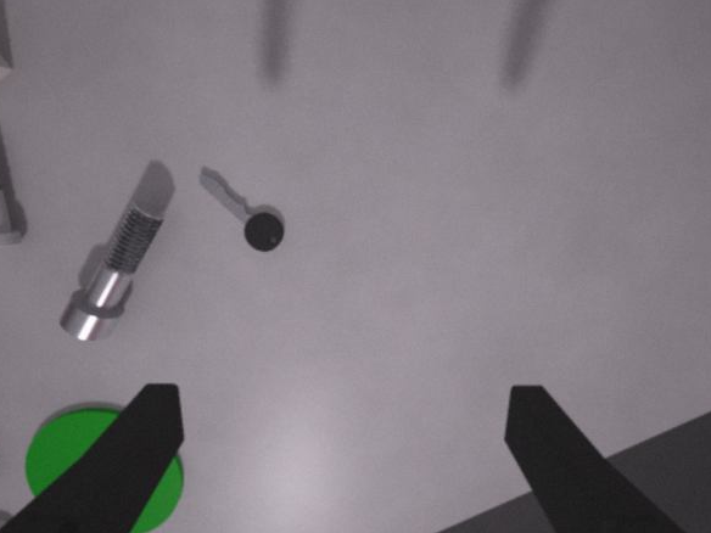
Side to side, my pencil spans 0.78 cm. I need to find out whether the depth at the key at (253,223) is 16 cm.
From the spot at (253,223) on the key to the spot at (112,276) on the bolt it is 7 cm.
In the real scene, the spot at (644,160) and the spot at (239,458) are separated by 28 cm, point to point.
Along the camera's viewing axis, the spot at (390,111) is 19 cm out.
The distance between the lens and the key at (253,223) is 20 cm.
